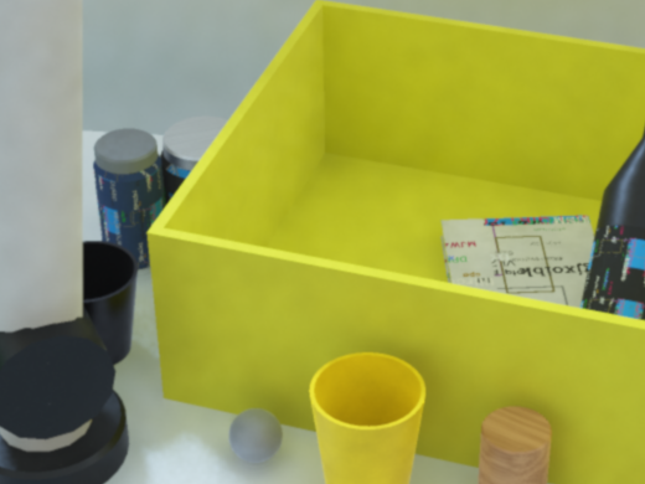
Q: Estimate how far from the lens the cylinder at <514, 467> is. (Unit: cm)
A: The cylinder at <514, 467> is at a depth of 117.7 centimeters.
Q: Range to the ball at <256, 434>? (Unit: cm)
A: Seen from the camera, the ball at <256, 434> lies at a depth of 125.3 centimeters.
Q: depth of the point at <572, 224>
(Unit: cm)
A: The depth of the point at <572, 224> is 149.9 centimeters.
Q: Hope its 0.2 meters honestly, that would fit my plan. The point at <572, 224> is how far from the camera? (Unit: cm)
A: The z-distance from the camera to the point at <572, 224> is 149.9 centimeters.
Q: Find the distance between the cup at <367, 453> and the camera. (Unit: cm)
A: Along the camera's viewing axis, the cup at <367, 453> is 116.1 centimeters out.
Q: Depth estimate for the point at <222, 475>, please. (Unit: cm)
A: The range from the camera to the point at <222, 475> is 126.9 centimeters.
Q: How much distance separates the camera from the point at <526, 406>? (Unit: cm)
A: The depth at the point at <526, 406> is 121.8 centimeters.
